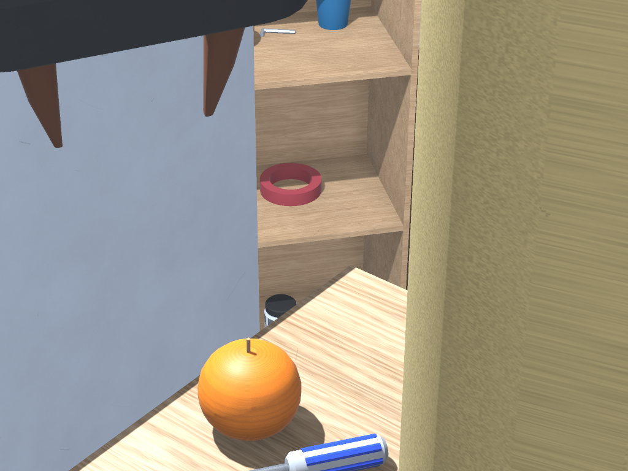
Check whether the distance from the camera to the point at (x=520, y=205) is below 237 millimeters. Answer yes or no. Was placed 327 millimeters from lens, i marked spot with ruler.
no

